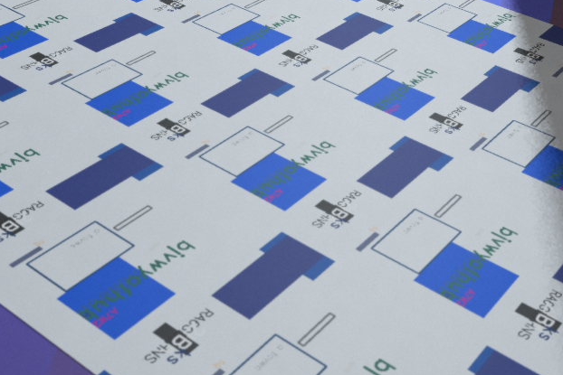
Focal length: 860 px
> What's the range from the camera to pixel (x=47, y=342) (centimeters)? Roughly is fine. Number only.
18
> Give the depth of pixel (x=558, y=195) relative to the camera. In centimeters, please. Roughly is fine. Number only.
22
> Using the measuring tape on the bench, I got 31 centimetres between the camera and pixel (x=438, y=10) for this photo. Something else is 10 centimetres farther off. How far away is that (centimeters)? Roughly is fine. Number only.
41
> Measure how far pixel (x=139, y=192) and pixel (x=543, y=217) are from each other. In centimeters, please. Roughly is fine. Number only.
10
